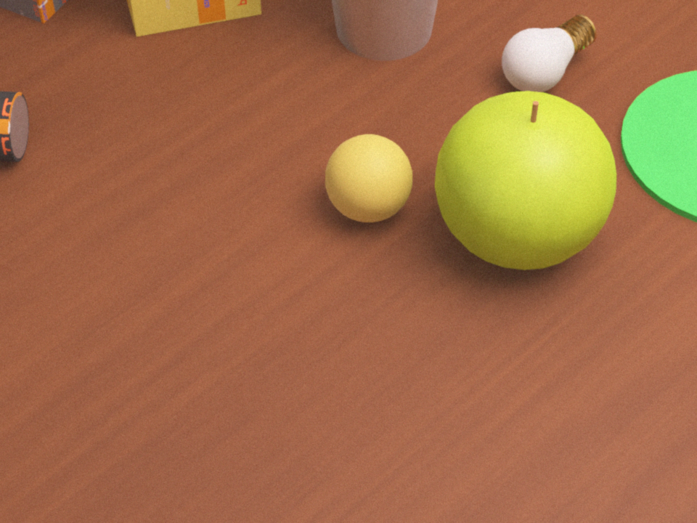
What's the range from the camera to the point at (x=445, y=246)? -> 62.7 centimeters
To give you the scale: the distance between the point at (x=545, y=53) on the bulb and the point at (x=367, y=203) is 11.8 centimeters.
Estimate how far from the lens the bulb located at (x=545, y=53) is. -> 61.6 centimeters
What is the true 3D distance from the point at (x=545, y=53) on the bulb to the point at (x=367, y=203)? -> 11.8 centimeters
